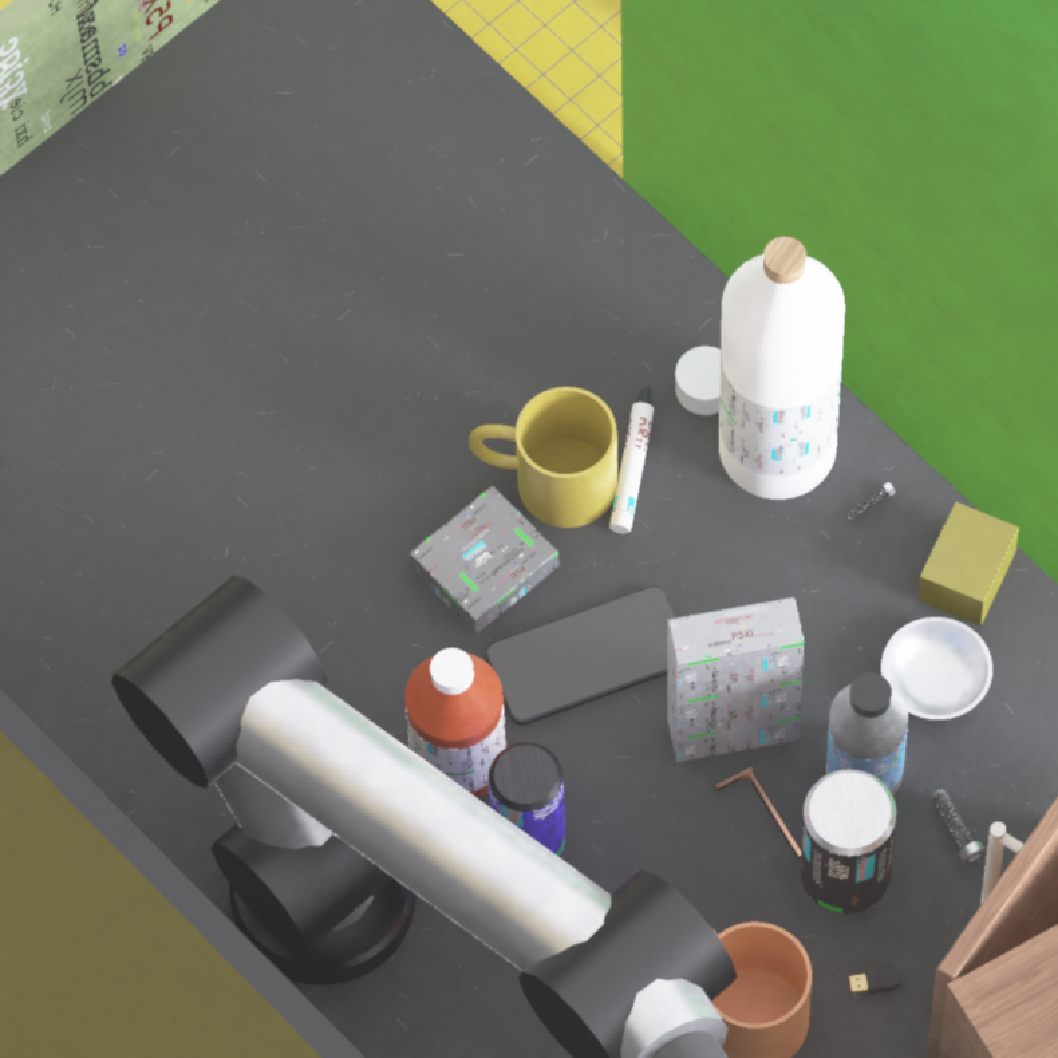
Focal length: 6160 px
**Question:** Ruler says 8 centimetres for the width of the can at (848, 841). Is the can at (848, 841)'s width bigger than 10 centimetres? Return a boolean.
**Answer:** False

